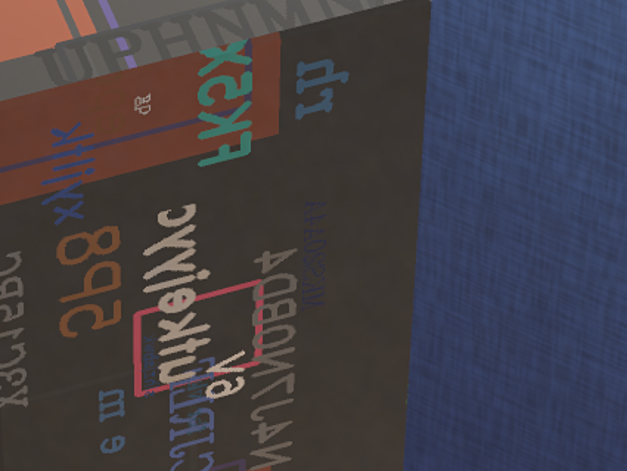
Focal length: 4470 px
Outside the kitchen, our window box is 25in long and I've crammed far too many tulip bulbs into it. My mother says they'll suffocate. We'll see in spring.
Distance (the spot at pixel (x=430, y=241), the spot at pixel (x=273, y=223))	27in.
